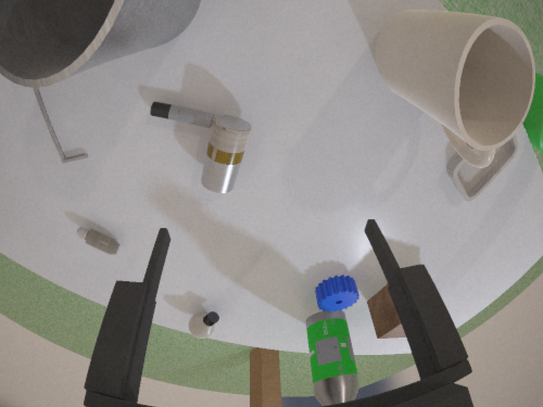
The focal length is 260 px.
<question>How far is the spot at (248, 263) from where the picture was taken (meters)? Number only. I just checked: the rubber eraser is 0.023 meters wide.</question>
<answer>0.275</answer>
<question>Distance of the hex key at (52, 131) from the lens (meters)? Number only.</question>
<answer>0.159</answer>
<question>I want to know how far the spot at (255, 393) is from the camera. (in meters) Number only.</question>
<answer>1.701</answer>
